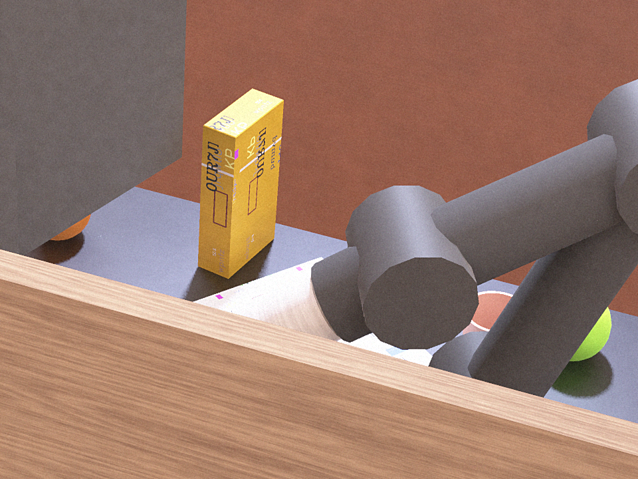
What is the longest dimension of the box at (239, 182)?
19 centimetres
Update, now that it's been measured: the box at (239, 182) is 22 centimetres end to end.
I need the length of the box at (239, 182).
22 centimetres
